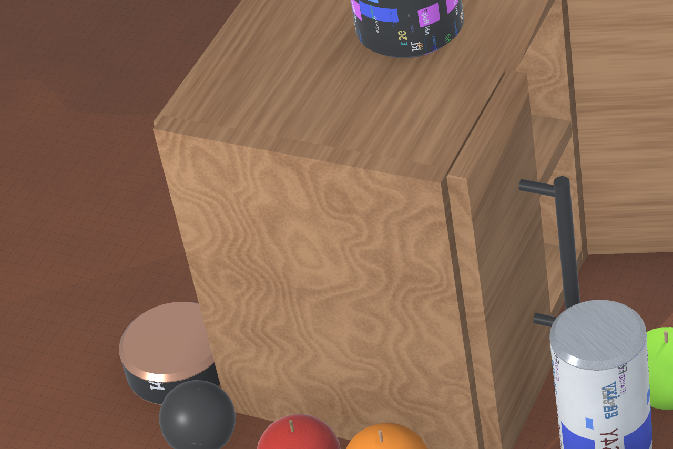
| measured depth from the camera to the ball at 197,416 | 1.51 metres |
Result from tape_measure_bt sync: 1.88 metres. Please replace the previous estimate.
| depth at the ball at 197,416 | 1.88 metres |
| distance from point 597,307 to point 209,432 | 0.37 metres |
